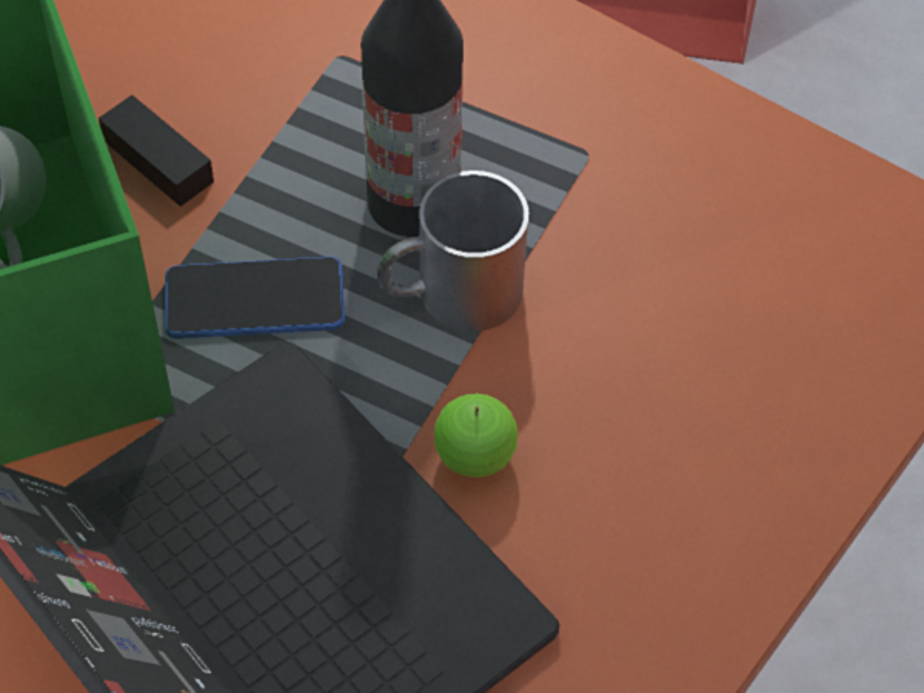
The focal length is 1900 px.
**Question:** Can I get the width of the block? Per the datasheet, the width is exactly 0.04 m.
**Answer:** Measured across, the block comes to 0.04 m.

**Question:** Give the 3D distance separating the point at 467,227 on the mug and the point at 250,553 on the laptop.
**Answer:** The Euclidean distance from the point at 467,227 on the mug to the point at 250,553 on the laptop measures 0.3 m.

